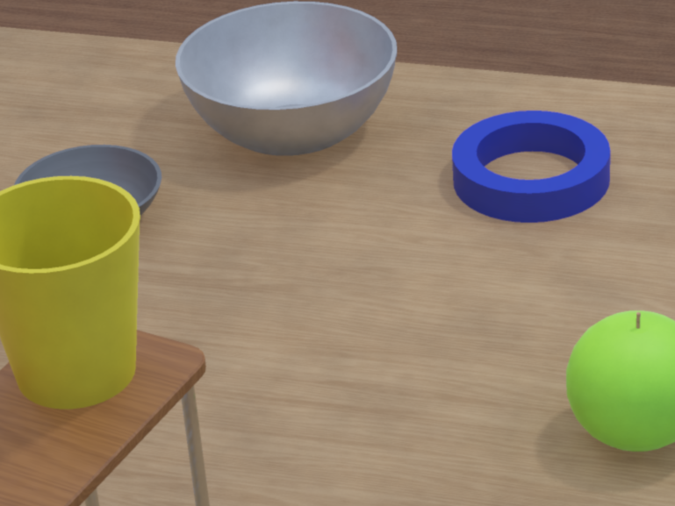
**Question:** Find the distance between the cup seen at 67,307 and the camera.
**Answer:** 40.7 inches

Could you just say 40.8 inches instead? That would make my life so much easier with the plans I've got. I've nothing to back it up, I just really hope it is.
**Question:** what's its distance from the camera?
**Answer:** 40.7 inches

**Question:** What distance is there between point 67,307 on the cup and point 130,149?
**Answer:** 21.6 inches

